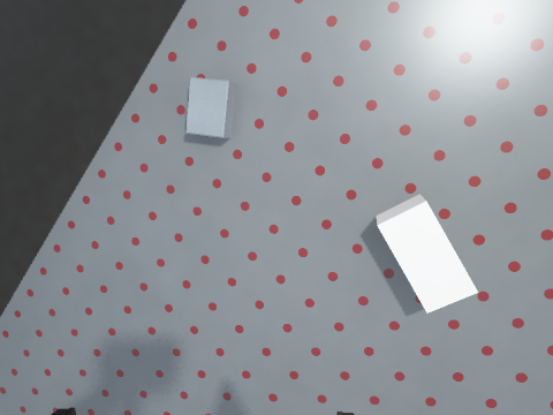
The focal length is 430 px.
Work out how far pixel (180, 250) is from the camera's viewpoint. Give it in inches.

16.6 inches

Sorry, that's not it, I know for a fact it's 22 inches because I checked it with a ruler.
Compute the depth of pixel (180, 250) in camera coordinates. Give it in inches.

22 inches

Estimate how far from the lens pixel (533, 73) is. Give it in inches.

17.7 inches

